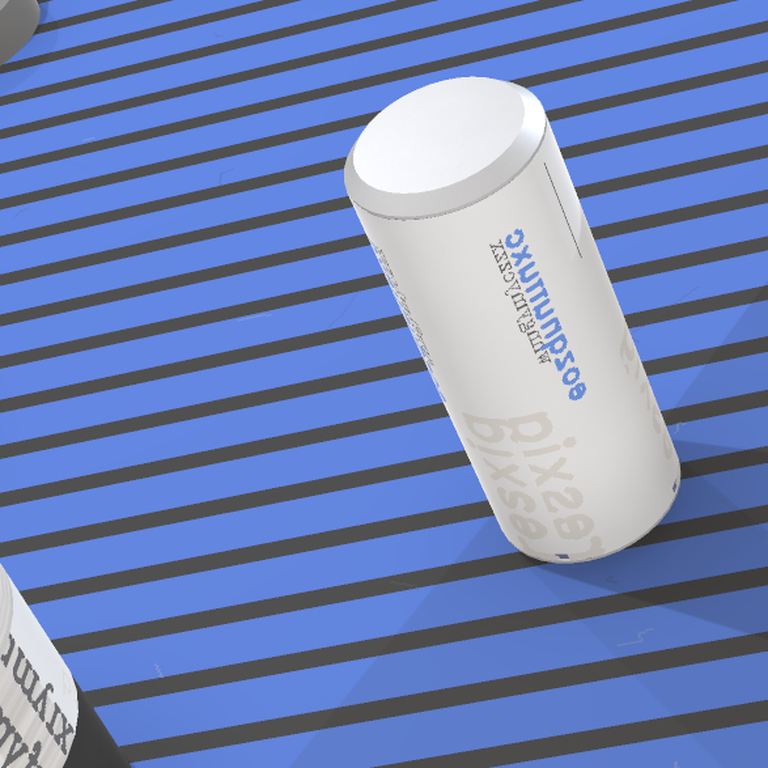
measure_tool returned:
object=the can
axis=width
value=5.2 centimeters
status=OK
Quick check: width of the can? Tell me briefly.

According to the information above, 5.2 centimeters.

